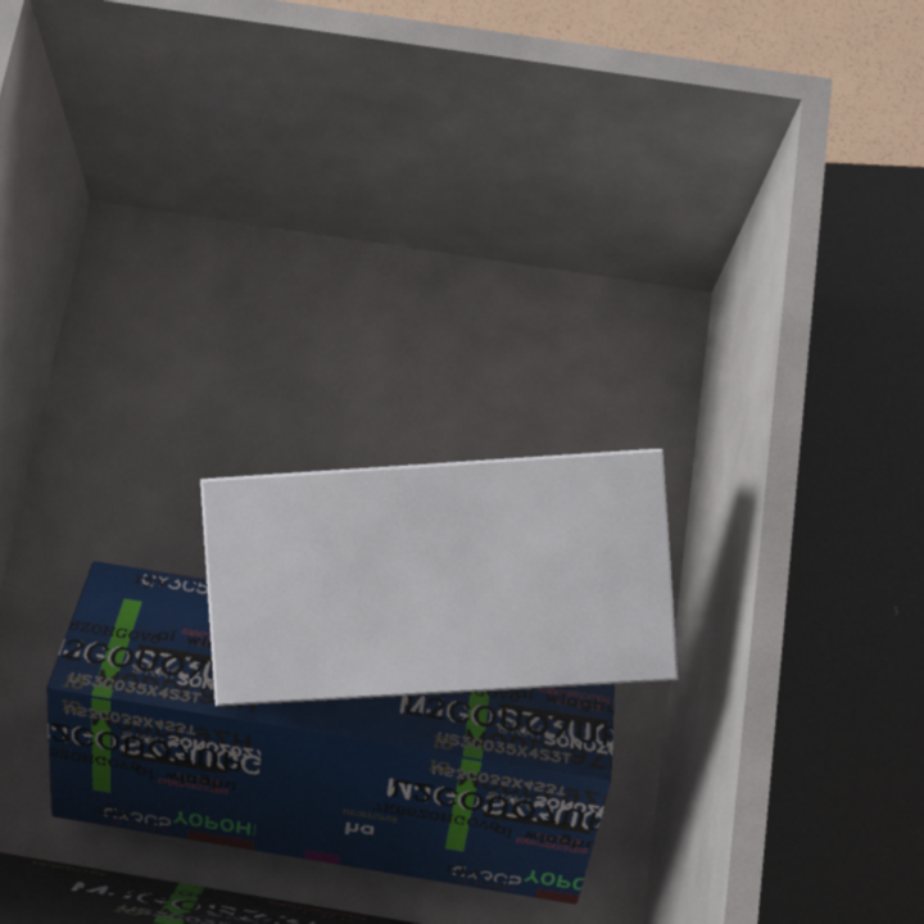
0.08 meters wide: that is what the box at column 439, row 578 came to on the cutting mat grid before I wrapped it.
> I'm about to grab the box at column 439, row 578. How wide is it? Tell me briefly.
0.08 meters
